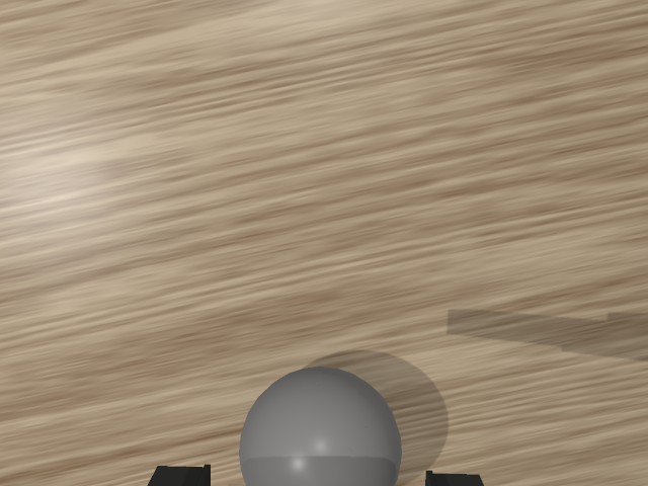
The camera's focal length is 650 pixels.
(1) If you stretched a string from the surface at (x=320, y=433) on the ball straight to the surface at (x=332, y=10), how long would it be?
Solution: roughly 173 millimeters
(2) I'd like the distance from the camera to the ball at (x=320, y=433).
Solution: roughly 240 millimeters
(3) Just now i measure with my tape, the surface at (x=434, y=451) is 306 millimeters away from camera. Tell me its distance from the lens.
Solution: 306 millimeters
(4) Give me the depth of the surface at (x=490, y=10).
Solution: roughly 278 millimeters
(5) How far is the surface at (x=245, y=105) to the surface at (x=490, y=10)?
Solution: roughly 113 millimeters
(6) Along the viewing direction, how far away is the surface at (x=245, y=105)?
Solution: roughly 282 millimeters
